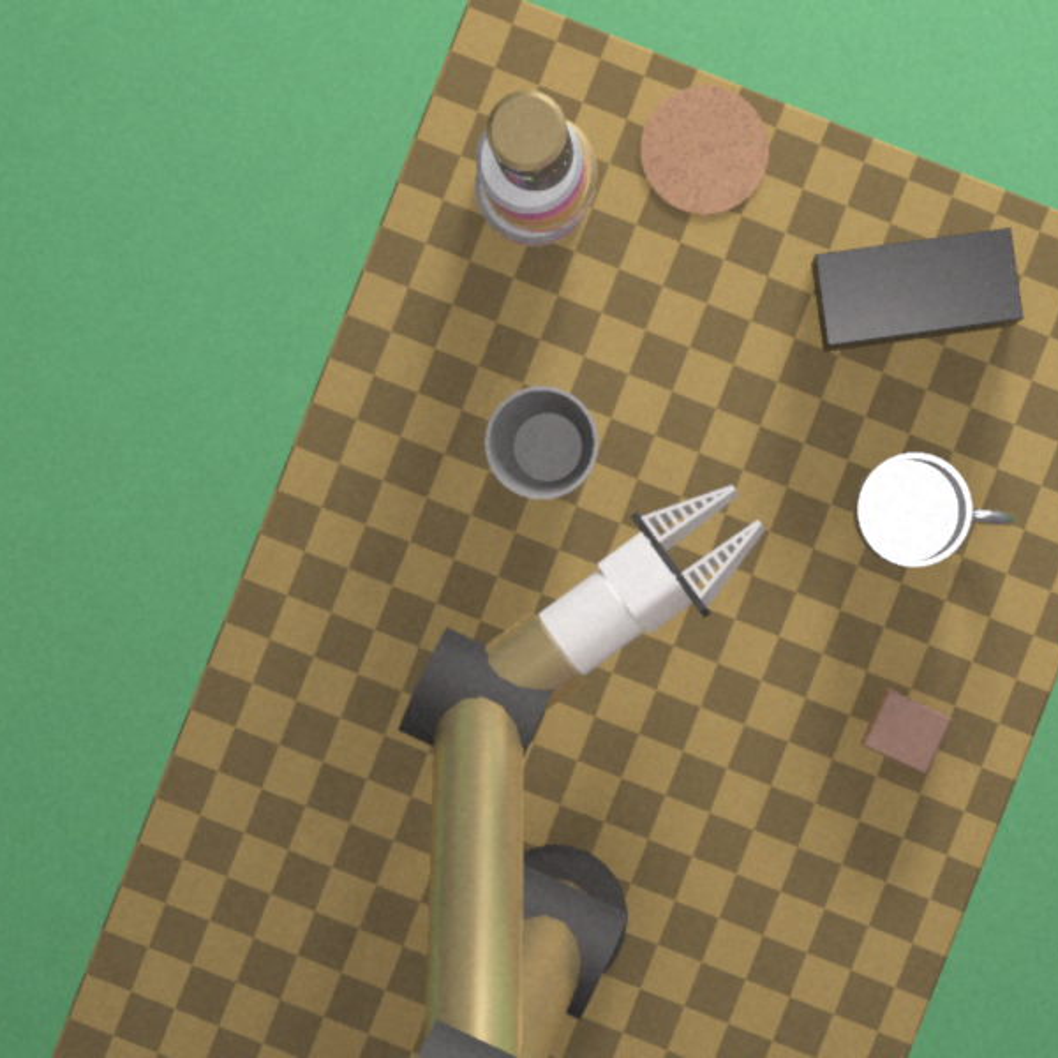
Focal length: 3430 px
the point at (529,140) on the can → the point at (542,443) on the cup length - 1.2 ft
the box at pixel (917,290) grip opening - 0.2 ft
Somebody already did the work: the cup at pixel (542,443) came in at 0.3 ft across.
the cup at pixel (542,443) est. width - 0.3 ft
